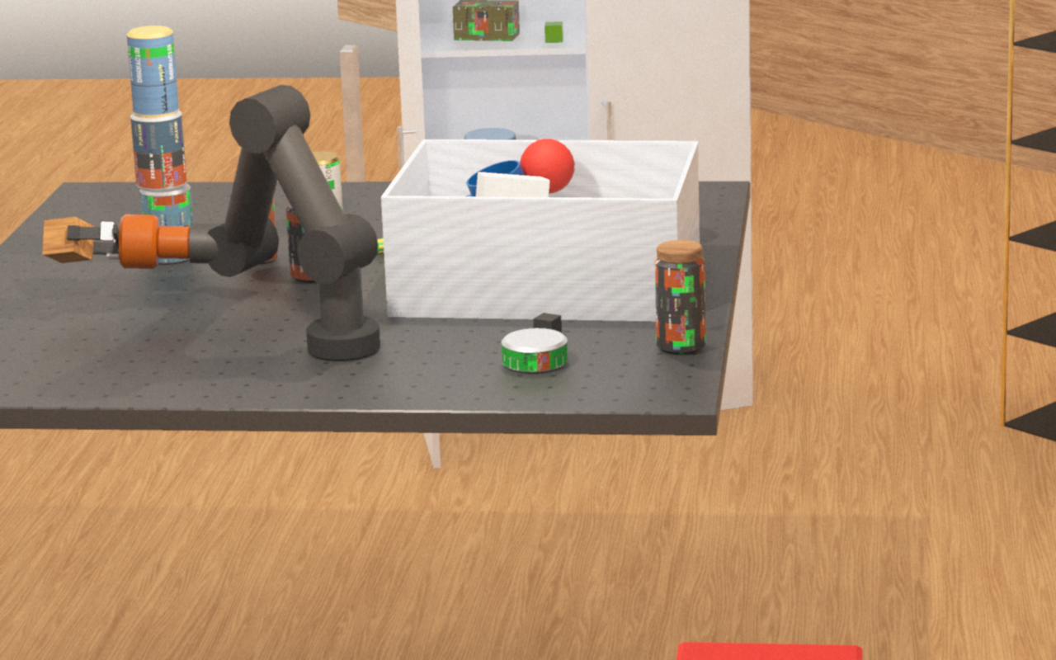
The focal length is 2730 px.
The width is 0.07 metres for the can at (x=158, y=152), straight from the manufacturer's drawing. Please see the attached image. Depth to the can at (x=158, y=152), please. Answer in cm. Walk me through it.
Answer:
True size ≈ 7.0 cm (as stated)
Endpoints: (134, 153), (184, 149)
Size in pixels = √((184 − 134)² + (153 − 149)²) = 50 px
Depth = focal length × true size ÷ size in pixels = 2730 × 7.0 ÷ 50 = 382.2 cm
